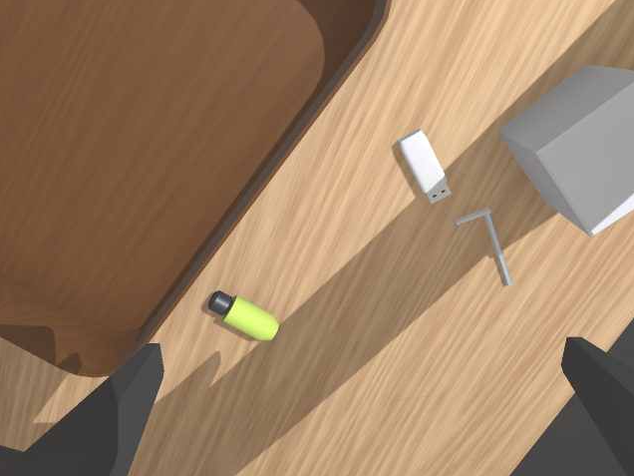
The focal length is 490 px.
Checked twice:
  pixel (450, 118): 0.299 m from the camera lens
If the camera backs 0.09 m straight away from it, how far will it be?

0.389 m

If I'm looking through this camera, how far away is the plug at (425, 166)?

0.302 m

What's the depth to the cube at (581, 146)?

0.245 m

